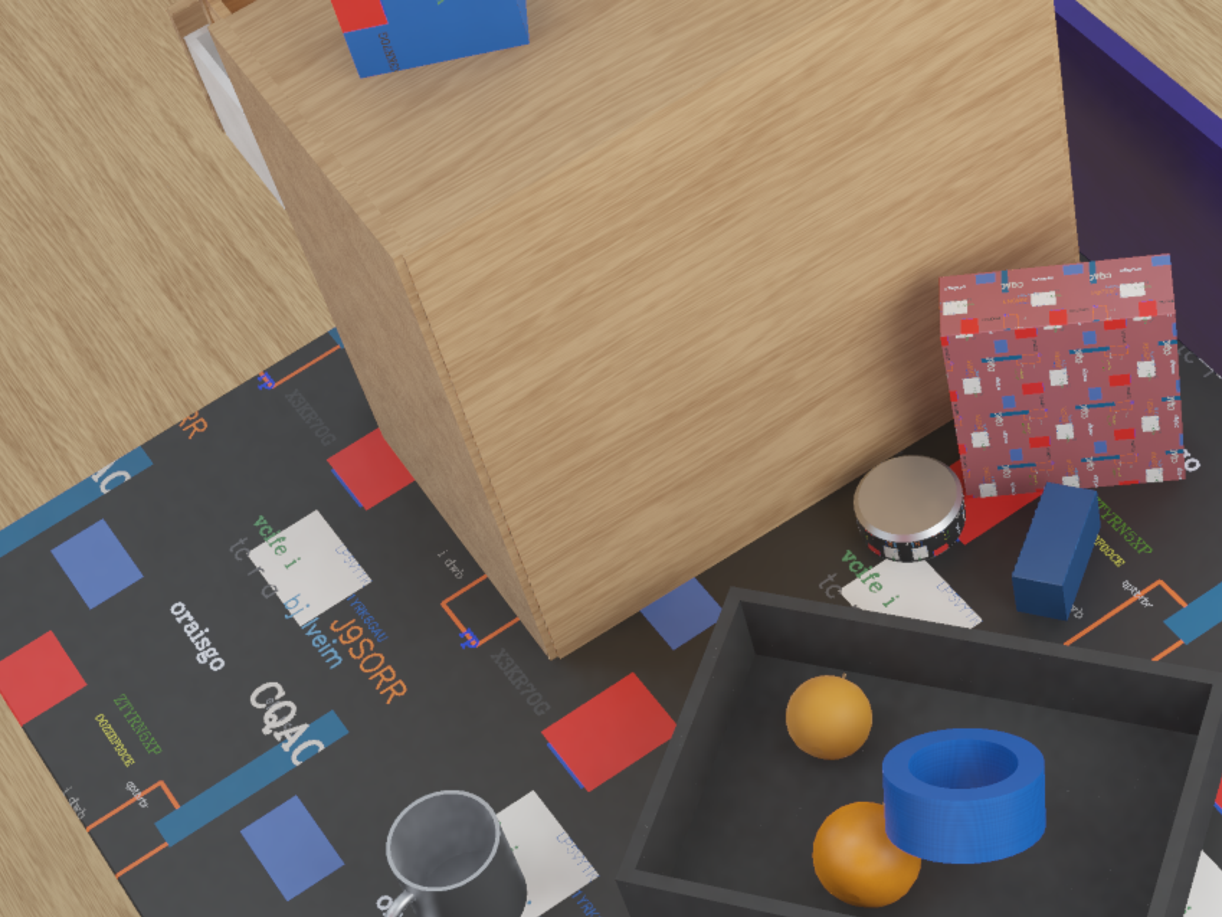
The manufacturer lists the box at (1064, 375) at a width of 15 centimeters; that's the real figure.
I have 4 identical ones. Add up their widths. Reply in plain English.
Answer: Going by the figure you gave, it's 60 centimeters.
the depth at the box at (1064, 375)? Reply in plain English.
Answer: The box at (1064, 375) has a depth from the camera of 187 centimeters.
